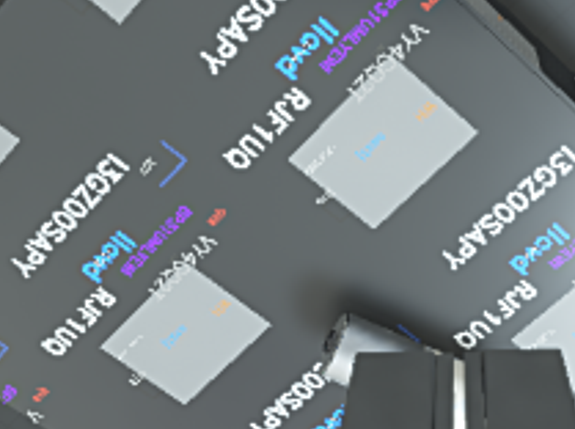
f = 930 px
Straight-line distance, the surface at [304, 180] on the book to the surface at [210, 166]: 1.9 centimetres.
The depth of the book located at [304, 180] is 19.2 centimetres.
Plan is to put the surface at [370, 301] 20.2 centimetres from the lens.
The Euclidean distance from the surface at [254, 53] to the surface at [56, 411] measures 10.2 centimetres.
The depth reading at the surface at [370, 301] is 20.5 centimetres.
